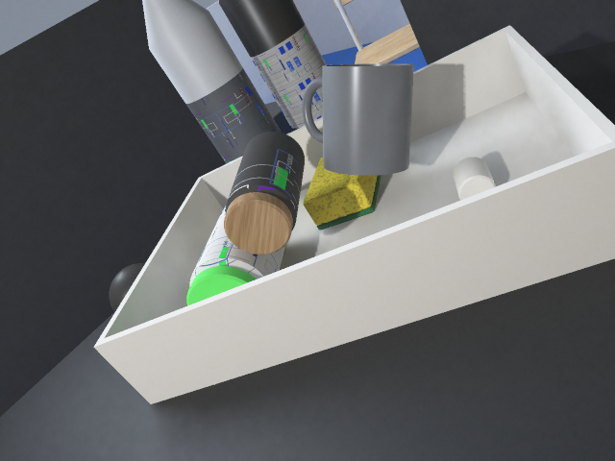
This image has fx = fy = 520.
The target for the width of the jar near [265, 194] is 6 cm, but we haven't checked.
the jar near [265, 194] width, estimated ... 5.8 cm
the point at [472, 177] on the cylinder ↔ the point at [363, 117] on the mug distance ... 10.5 cm
